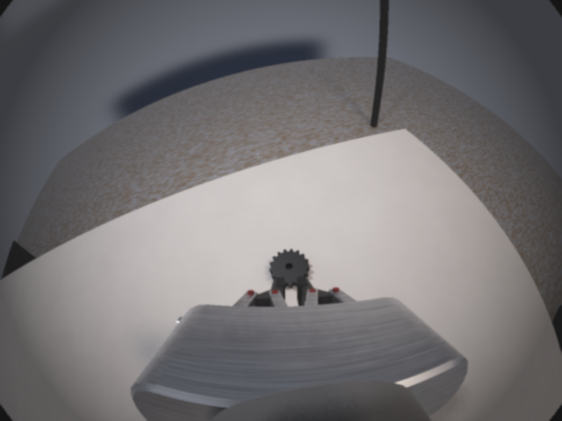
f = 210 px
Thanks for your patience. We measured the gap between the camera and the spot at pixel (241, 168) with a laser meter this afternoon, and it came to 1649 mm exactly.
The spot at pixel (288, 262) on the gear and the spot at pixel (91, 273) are 303 mm apart.
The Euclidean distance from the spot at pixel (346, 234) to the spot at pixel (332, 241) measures 19 mm.
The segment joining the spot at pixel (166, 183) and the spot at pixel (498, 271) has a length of 2011 mm.
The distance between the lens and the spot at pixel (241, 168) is 1649 mm.
